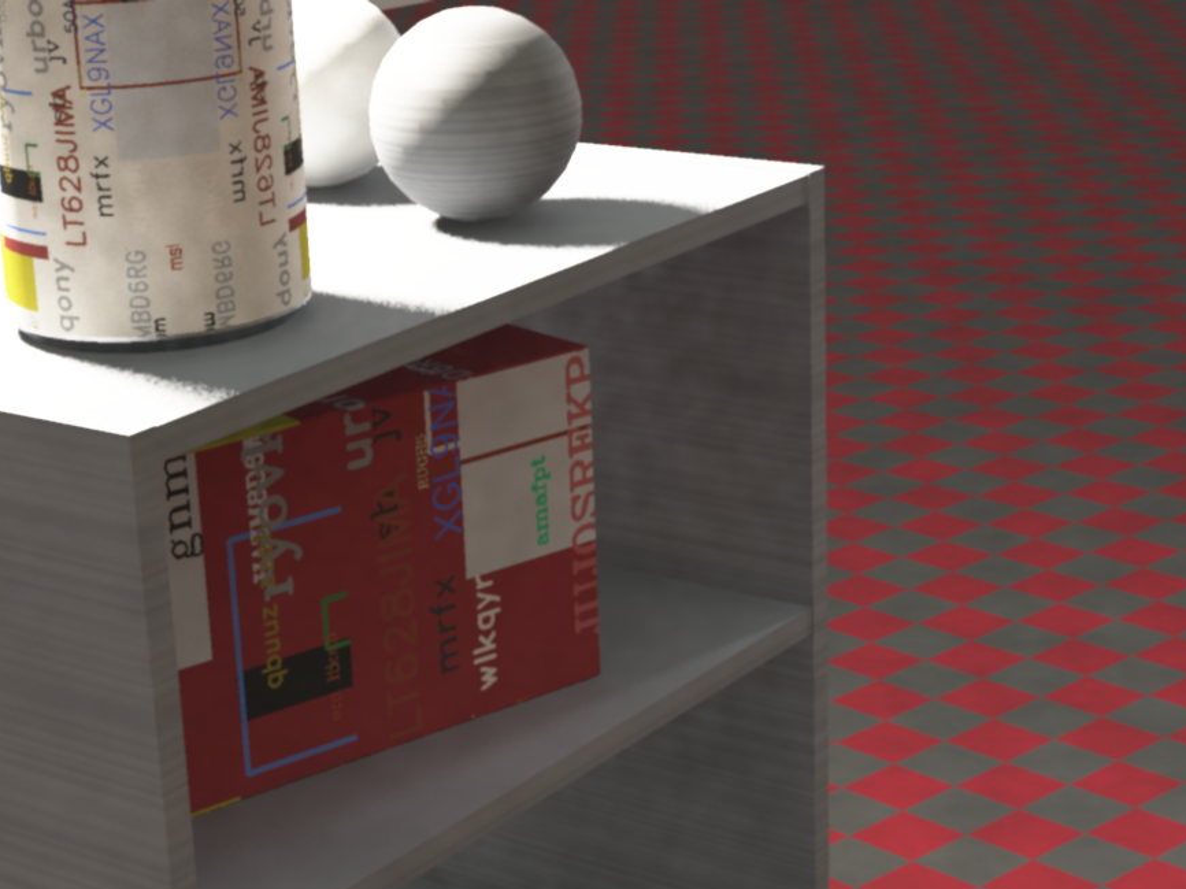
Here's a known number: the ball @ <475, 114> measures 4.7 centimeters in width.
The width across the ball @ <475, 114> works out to 4.7 centimeters.
